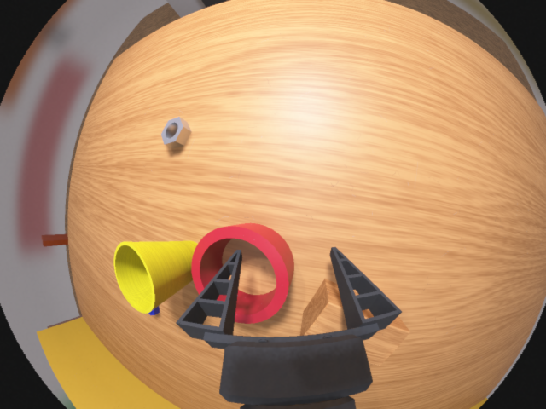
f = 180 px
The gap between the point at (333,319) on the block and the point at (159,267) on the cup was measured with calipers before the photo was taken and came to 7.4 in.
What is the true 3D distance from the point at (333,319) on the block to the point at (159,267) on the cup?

7.4 in

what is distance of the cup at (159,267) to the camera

6.1 in

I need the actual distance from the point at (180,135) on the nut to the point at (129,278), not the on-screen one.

9.2 in

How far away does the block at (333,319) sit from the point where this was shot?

5.9 in

